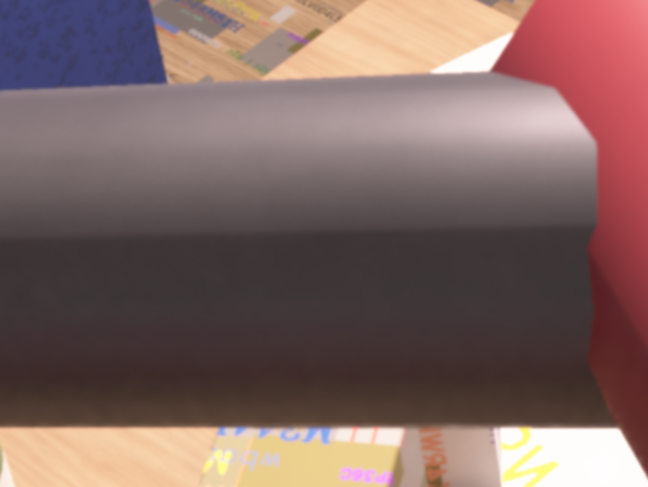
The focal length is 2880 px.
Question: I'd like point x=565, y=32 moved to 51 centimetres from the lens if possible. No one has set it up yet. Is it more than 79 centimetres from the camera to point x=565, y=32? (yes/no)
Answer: No

